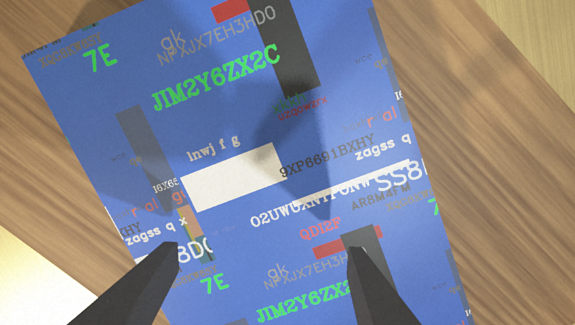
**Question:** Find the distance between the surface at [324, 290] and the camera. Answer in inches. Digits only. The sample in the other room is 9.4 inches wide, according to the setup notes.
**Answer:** 7.6

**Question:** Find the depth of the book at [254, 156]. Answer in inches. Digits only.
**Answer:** 6.9

